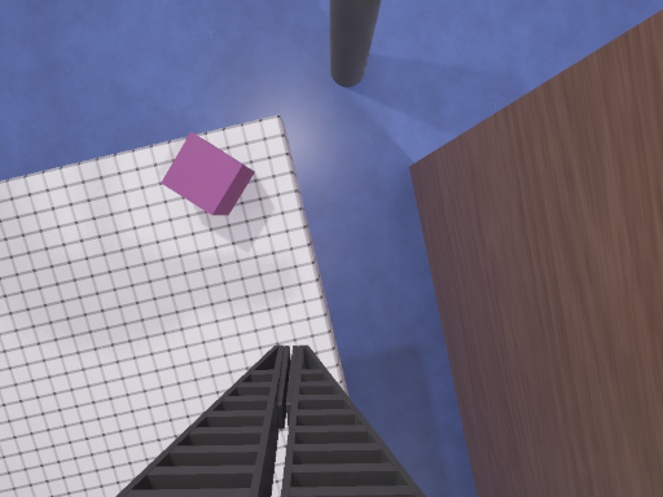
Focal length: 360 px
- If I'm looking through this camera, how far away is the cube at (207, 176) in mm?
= 191
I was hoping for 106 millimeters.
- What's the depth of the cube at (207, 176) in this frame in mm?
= 191
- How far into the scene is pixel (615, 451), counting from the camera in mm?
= 363
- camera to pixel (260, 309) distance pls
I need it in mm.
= 231
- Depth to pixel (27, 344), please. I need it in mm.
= 233
